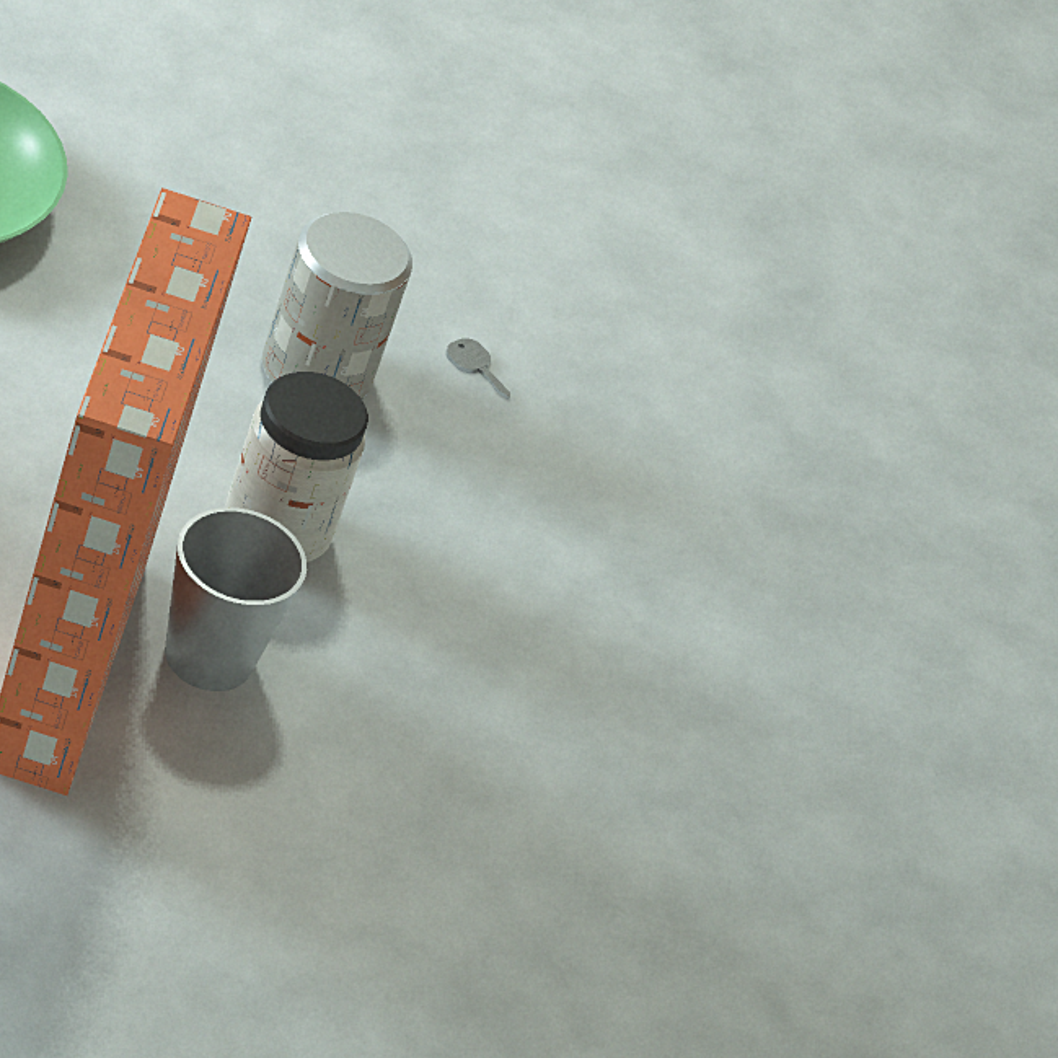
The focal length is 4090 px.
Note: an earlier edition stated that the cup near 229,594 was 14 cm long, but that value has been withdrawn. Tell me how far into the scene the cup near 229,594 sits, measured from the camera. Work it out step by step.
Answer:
True size ≈ 10.7 cm
Opposite edges: (225, 690), (247, 511)
Size in pixels = √((247 − 225)² + (690 − 511)²) = 180 px
Depth = focal length × true size ÷ size in pixels = 4090 × 10.7 ÷ 180 = 243.1 cm
